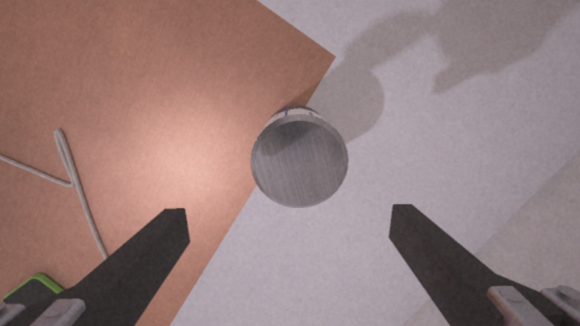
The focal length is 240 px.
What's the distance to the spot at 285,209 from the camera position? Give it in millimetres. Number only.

311

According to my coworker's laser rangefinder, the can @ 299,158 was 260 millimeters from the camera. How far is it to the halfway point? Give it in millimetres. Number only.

130

